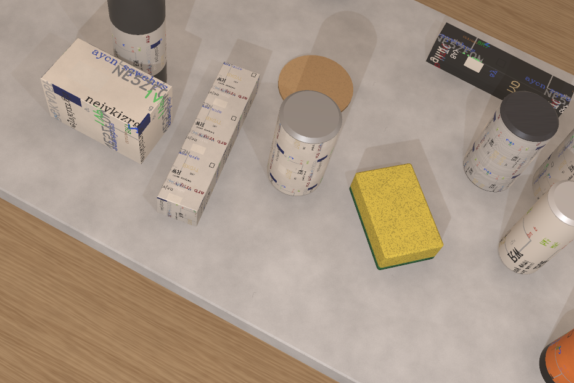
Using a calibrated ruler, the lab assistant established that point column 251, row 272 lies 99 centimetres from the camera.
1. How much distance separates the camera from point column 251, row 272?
99 centimetres.
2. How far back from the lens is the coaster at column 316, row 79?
116 centimetres.
